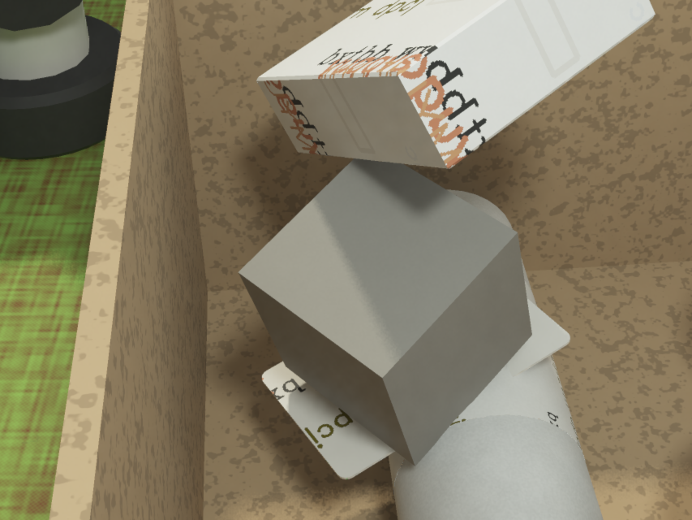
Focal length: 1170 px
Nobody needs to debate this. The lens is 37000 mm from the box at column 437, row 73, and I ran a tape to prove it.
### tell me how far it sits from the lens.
37000 mm can't be right. It looks like about 283 mm.

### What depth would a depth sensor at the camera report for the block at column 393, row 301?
Approximately 311 mm

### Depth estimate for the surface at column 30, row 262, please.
Approximately 506 mm

